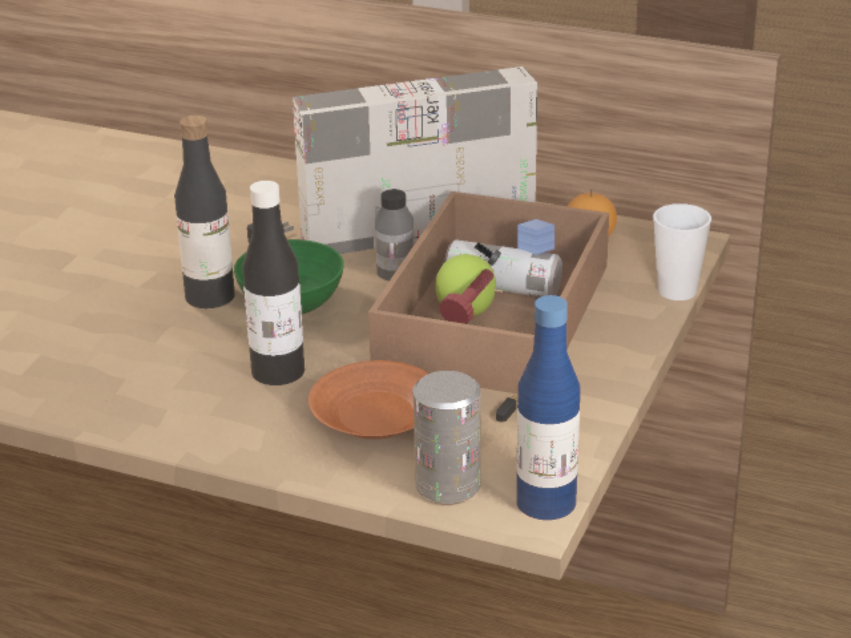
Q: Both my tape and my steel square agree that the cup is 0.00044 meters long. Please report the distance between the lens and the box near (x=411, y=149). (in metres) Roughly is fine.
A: Close to 2.1 meters.
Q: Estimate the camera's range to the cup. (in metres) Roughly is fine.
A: It's 2 meters away.
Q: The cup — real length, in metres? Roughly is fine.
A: About 0.1 meters, going by the photo. Is 0.00044 meters a typo?
